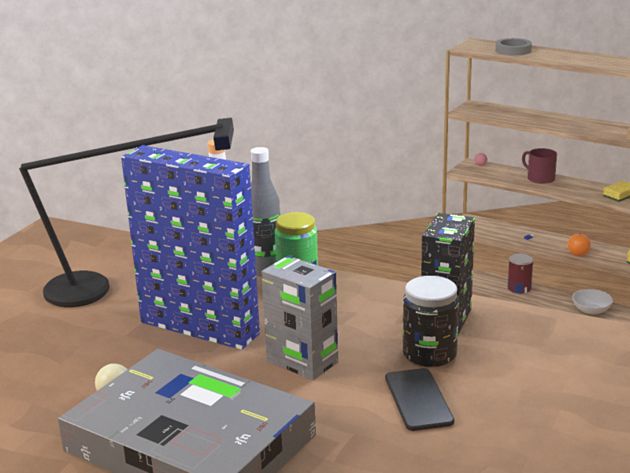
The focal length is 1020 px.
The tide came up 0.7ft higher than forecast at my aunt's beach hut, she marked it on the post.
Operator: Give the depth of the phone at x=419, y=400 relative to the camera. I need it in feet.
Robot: 4.8
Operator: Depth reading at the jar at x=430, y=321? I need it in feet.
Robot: 5
